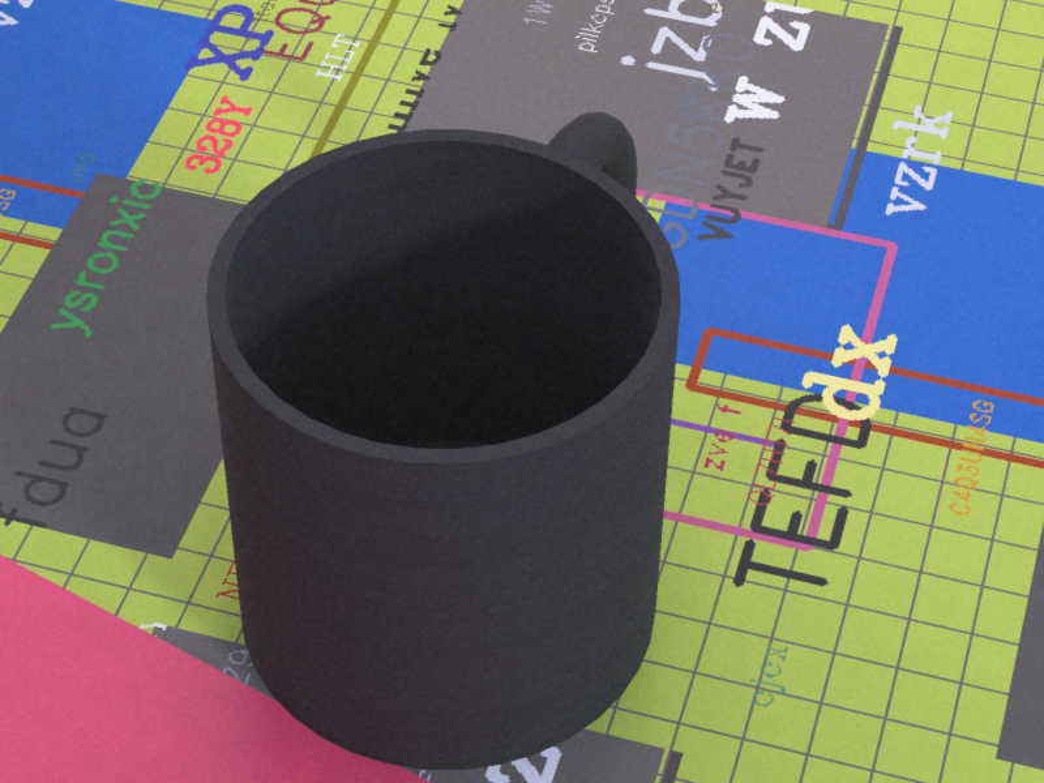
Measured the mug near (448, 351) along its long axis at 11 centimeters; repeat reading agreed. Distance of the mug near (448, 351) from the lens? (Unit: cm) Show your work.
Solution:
Actual size ≈ 11.0 cm (as stated)
Opposite edges: (425, 129), (495, 765)
Size in pixels = sqrt((495 - 425)^2 + (765 - 129)^2) = 640 px
Focal length ≈ 2570 px
Depth = focal length * actual size / size in pixels = 2570 * 11.0 / 640 = 44.2 cm
